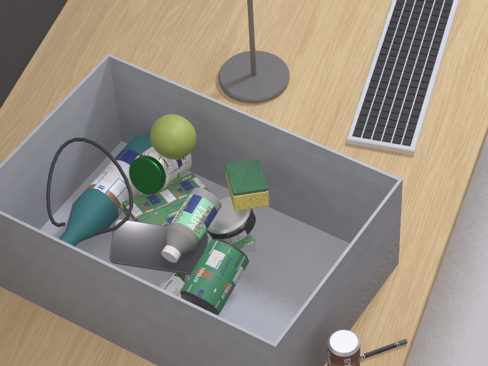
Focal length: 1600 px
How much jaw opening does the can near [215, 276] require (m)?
About 0.07 m
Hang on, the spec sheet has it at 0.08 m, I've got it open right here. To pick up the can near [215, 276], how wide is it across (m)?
0.08 m
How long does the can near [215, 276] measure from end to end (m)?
About 0.13 m
